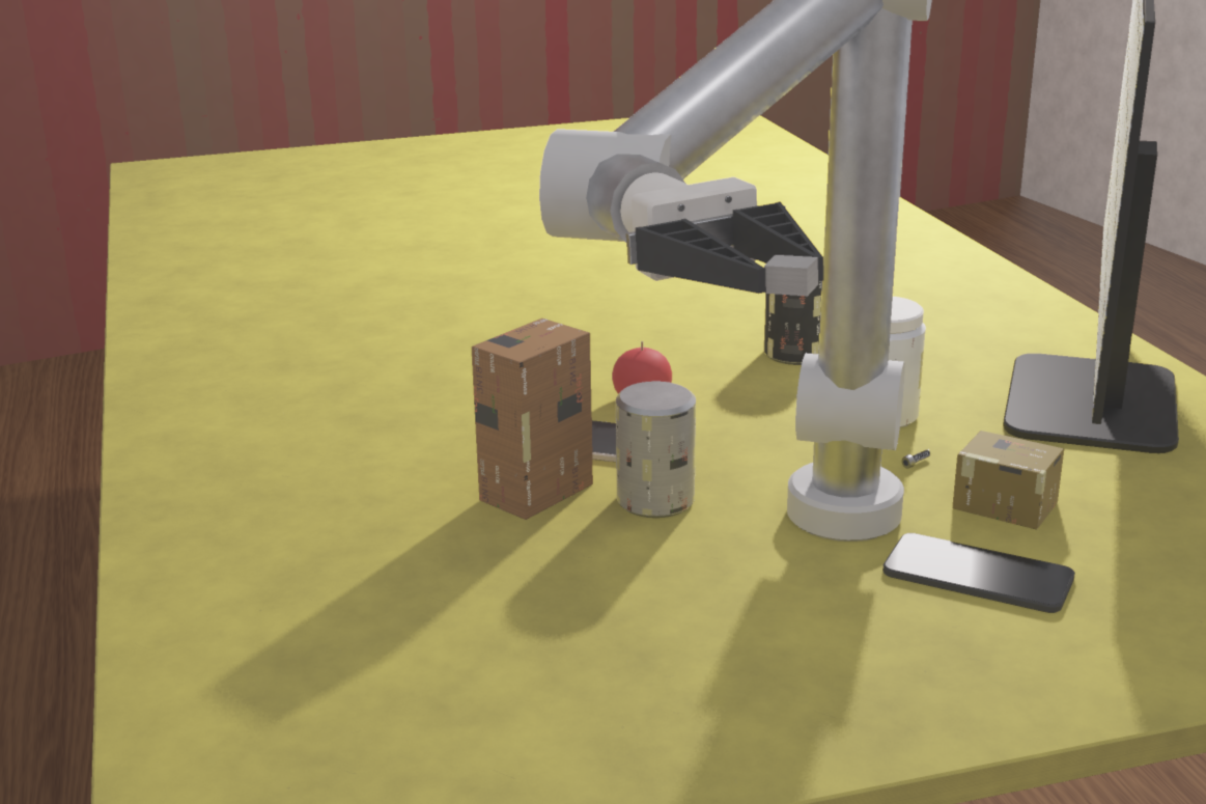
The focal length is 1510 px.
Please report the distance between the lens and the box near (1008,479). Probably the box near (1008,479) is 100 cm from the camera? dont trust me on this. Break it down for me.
Real span ≈ 9.2 cm
Opposite edges: (956, 468), (1057, 490)
Span in the image = √((1057 - 956)² + (490 - 468)²) = 103 px
Distance = focal length × real span / span in the image = 1510 × 9.2 / 103 = 134.9 cm
